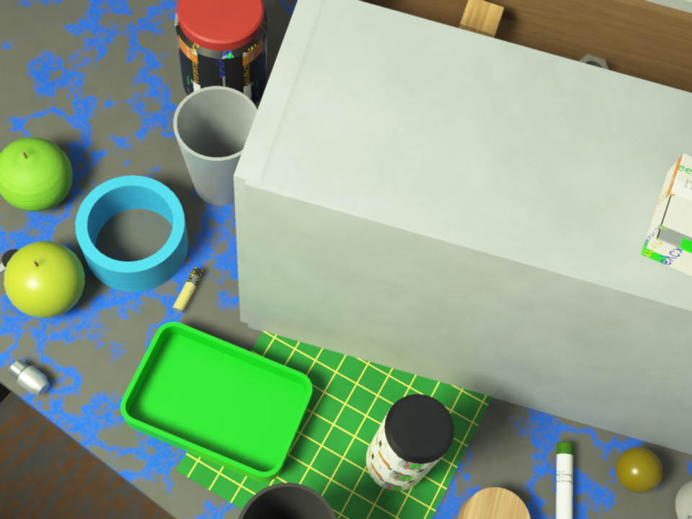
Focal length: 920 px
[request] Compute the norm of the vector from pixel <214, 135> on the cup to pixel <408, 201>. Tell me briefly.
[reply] About 0.34 m, straight-line.
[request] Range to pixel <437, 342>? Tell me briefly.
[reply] It's 0.75 m away.
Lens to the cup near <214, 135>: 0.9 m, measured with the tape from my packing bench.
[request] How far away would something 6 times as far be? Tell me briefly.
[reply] That would be 5.4 m.
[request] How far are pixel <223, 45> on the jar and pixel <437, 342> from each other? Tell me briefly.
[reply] It comes to 0.34 m.
